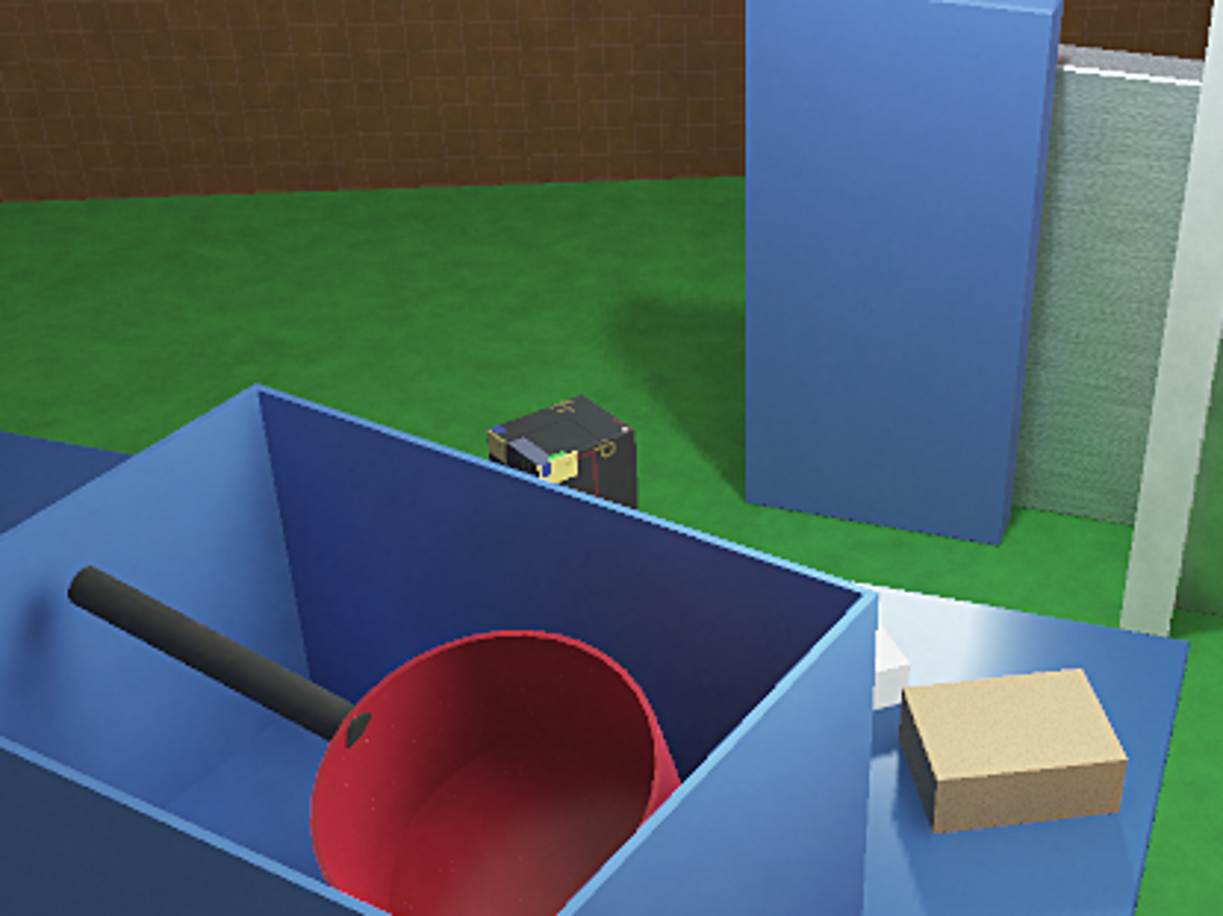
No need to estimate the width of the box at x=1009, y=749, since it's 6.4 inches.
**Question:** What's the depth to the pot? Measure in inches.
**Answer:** 50.9

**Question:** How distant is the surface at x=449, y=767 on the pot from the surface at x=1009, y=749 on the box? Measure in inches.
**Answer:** 16.9

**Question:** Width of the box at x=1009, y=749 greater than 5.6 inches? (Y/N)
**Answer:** Y

